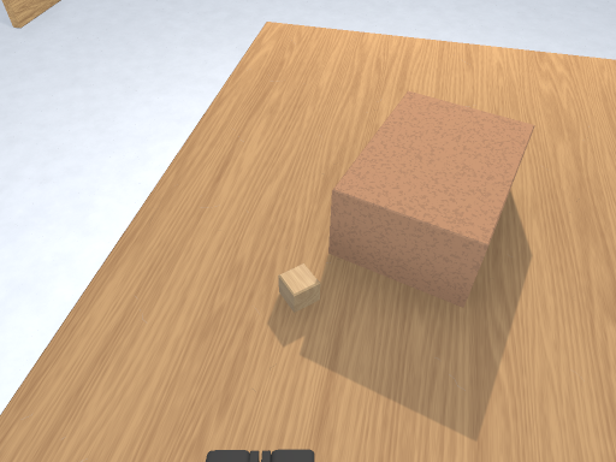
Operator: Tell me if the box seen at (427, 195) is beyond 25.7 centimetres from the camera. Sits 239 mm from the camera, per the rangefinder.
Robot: no
